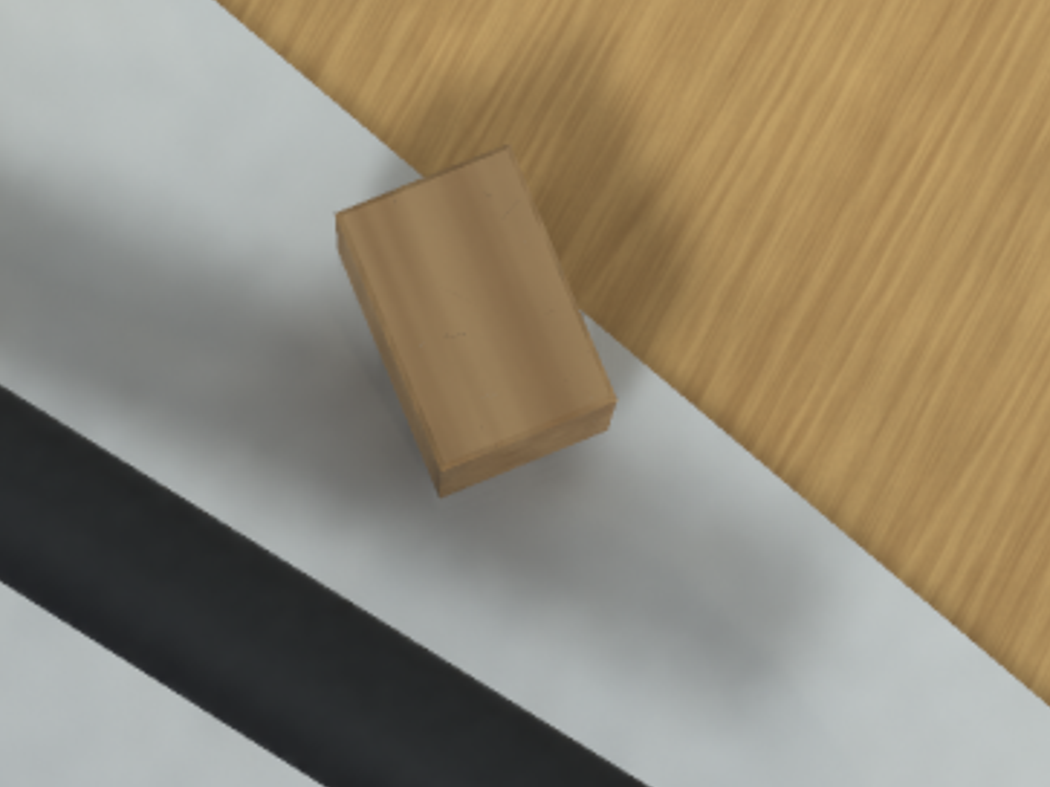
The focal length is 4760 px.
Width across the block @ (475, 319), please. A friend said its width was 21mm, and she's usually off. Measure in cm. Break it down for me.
Distance: about 64.3 cm
Endpoints: (381, 358), (566, 282)
Span in pixels = sqrt((566 - 381)^2 + (358 - 282)^2) = 200 px
True span = distance * span in pixels / focal length = 64.3 * 200 / 4760 = 2.7 cm
